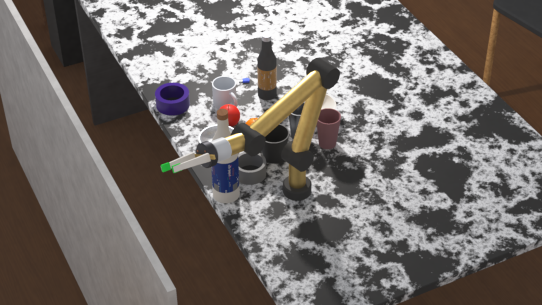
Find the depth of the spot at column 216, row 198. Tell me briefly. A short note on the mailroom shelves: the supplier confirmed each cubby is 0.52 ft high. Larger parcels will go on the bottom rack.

About 10 ft.

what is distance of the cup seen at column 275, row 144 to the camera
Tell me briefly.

It's 10 ft away.

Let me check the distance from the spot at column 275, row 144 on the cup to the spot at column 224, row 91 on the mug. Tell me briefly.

That's roughly 1 ft.

